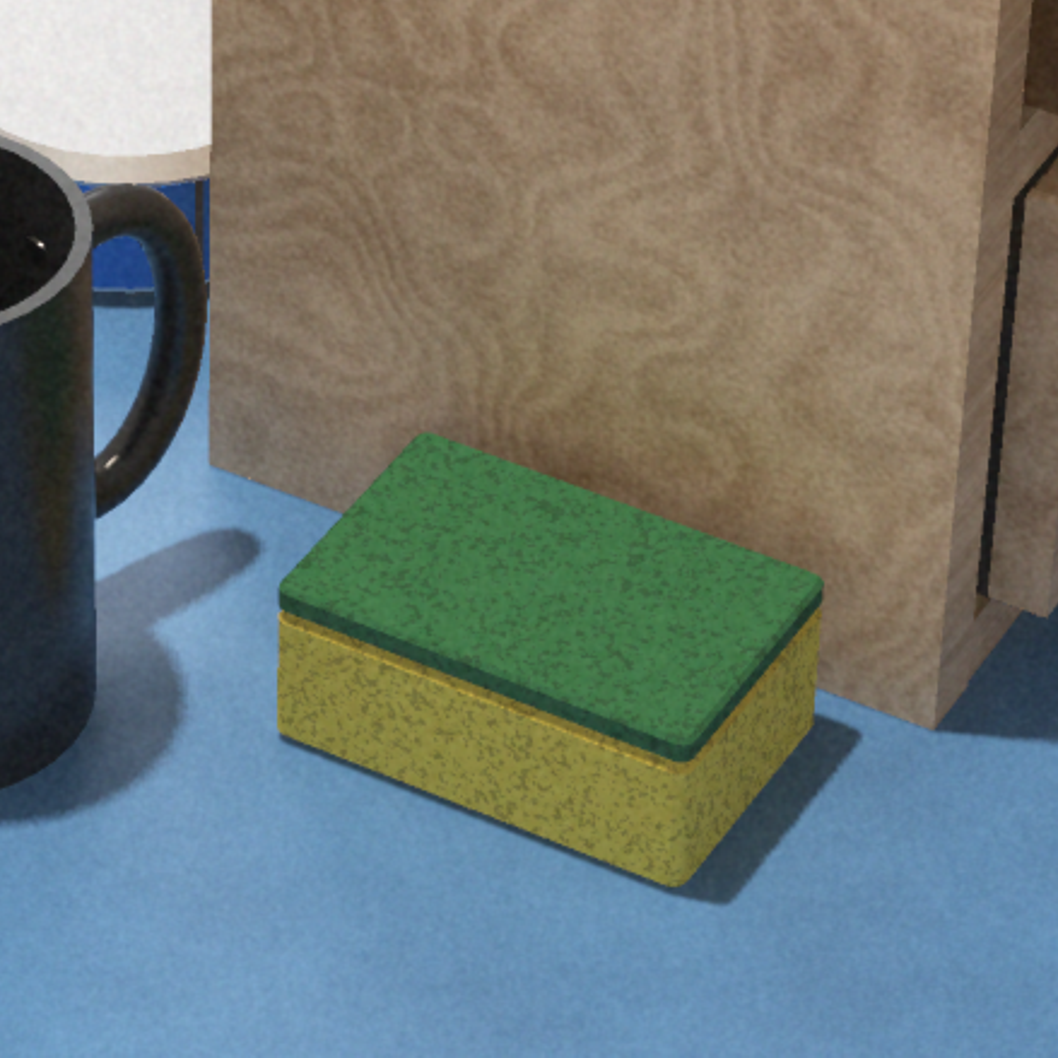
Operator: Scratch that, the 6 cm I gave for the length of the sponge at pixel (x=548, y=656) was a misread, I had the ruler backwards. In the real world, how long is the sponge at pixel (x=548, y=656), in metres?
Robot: Approx. 0.096 m
